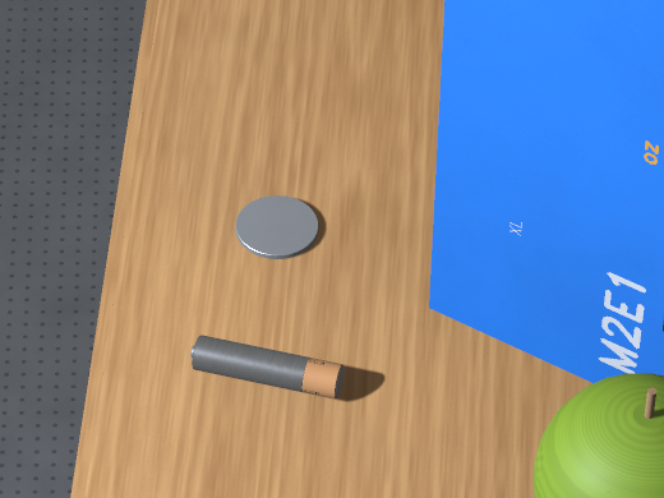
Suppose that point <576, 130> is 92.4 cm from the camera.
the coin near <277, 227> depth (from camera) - 103.1 cm.
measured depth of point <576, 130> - 92.4 cm.
